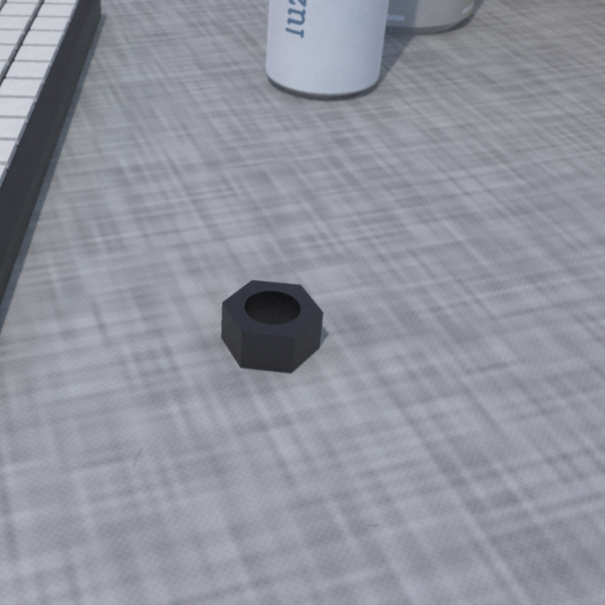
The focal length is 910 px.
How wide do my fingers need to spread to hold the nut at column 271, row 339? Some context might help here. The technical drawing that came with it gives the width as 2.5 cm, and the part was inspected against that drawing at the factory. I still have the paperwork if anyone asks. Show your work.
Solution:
Physical span = 2.5 cm (from the question)
No estimate is needed, so the answer is 2.5 cm.
